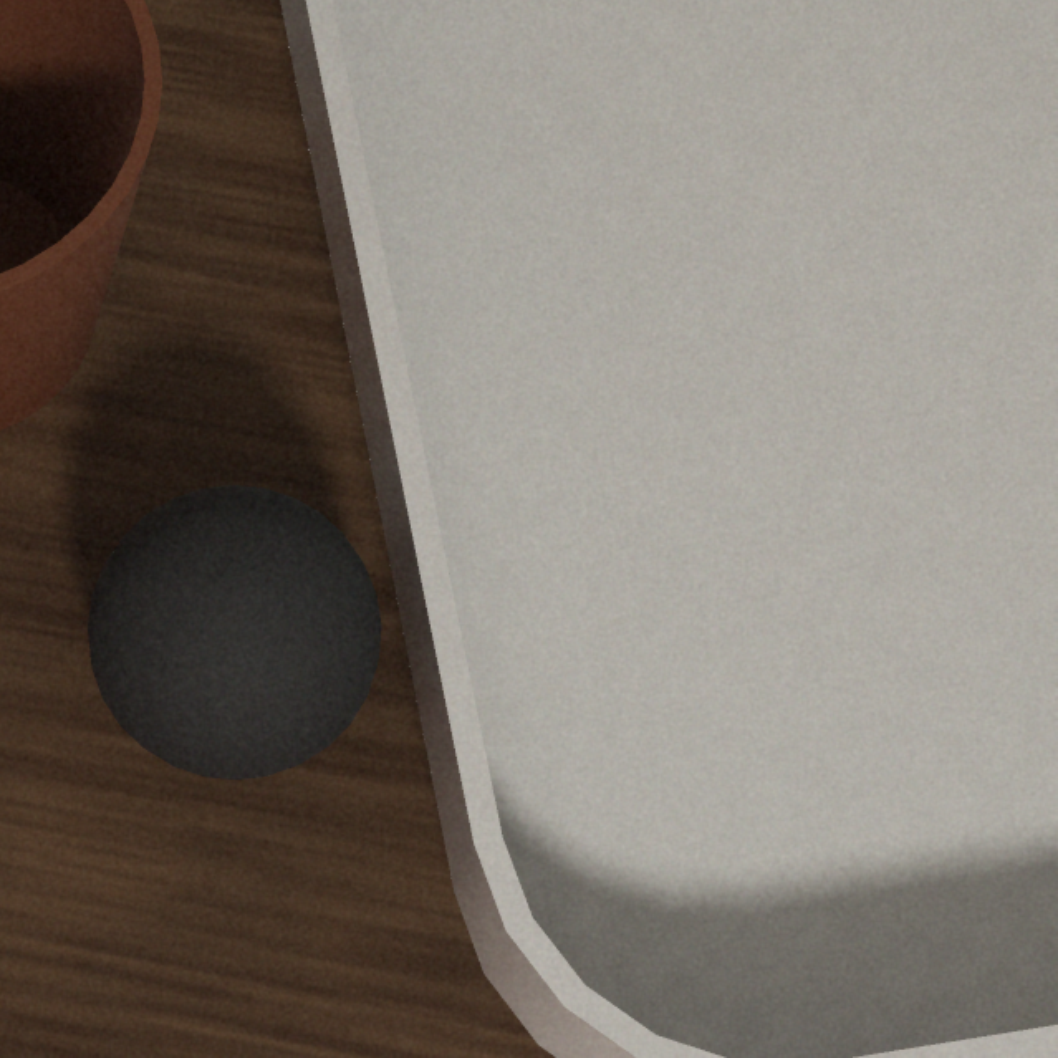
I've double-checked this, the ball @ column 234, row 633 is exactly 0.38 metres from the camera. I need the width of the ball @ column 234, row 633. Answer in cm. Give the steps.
Depth = 38.0 cm, as given
Edges: (131, 529), (338, 736)
Size in pixels = √((338 − 131)² + (736 − 529)²) = 293 px
Focal length ≈ 2740 px
Real size = depth × size in pixels ÷ focal length = 38.0 × 293 ÷ 2740 = 4.1 cm
